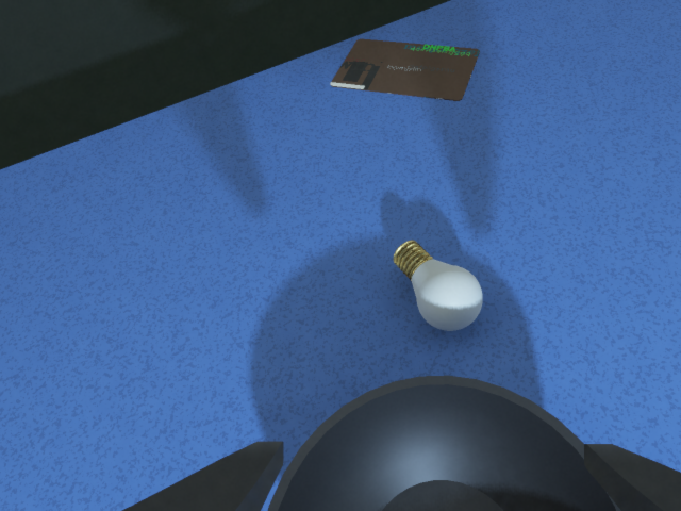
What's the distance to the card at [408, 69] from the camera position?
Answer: Its depth is about 31.6 cm.
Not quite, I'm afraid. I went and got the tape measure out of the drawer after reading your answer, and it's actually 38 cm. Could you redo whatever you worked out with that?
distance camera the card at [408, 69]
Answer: The depth is 38 cm.
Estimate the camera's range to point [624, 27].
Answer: 36.9 cm from the camera.
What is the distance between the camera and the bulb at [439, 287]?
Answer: It's 22.7 cm away.
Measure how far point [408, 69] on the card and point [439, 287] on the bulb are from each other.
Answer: Straight line: 22 cm.
